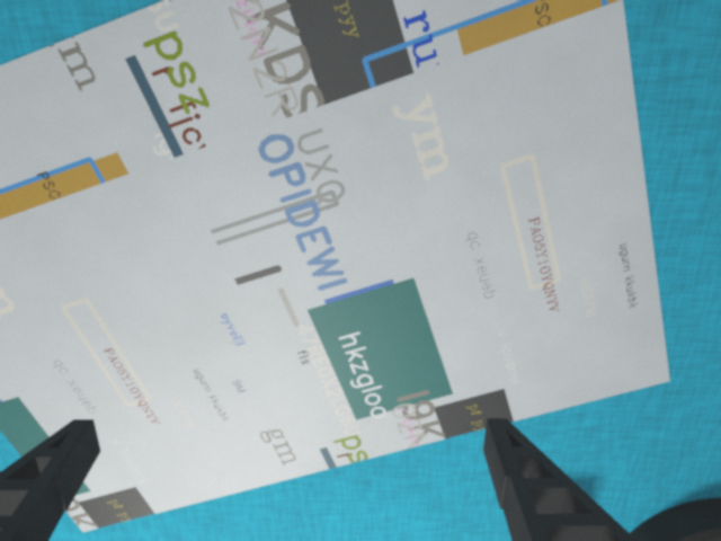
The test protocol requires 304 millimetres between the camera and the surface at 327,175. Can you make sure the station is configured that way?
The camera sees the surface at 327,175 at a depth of 213 millimetres.
